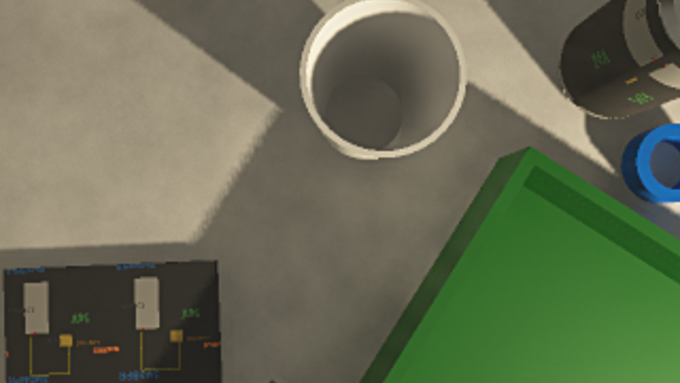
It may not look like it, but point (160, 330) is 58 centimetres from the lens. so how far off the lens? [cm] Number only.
58
